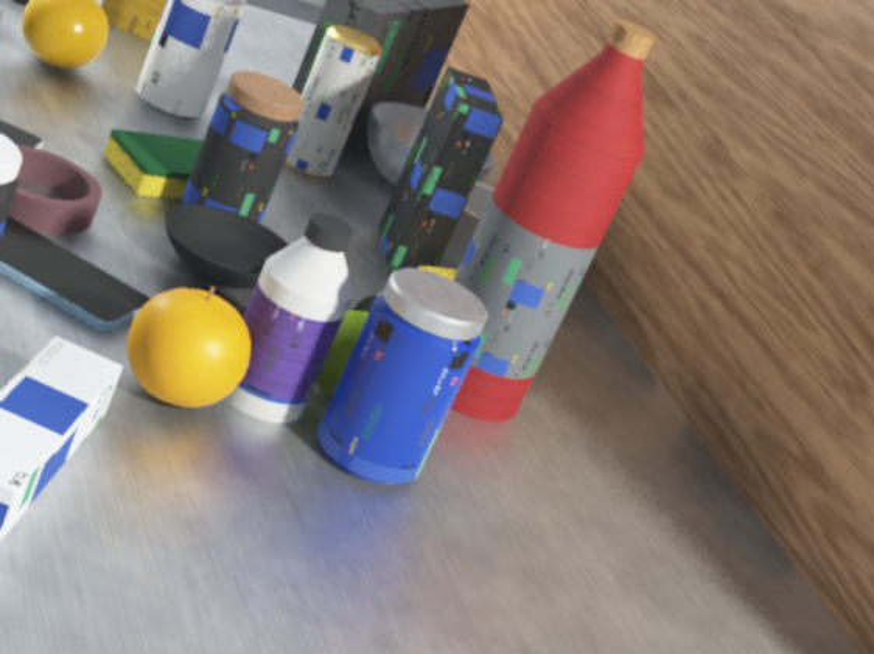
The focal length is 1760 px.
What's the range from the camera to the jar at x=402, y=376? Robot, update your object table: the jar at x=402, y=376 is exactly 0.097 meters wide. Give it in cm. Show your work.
True size ~ 9.7 cm (as stated)
Endpoints: (351, 354), (452, 400)
Apparent size = sqrt((452 - 351)**2 + (400 - 354)**2) = 111 px
Distance = focal length * true size / apparent size = 1760 * 9.7 / 111 = 153.8 cm
